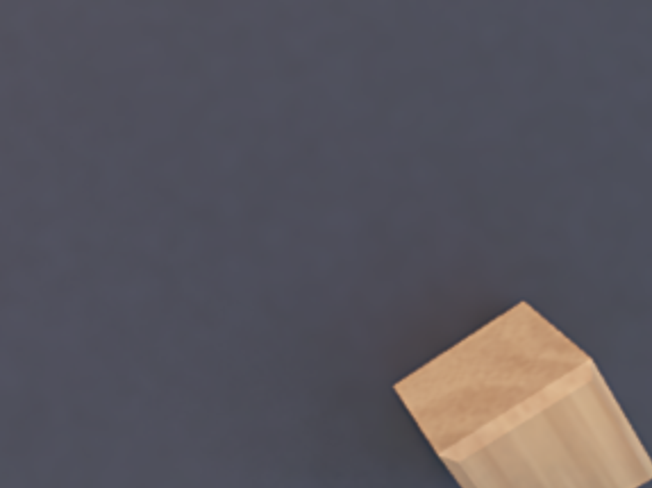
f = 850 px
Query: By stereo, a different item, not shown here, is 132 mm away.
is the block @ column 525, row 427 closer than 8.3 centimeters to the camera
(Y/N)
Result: N
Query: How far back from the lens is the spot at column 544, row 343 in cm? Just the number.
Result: 10.6
